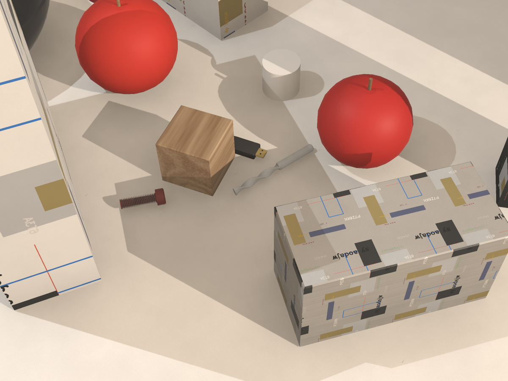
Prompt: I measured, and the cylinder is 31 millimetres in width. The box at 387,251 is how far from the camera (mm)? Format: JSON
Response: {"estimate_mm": 408}

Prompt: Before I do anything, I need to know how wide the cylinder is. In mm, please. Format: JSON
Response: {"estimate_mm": 31}

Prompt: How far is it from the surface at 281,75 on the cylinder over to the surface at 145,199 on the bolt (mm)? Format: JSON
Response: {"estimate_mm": 153}

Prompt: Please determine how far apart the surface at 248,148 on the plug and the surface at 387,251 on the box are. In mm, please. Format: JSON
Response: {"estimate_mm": 181}

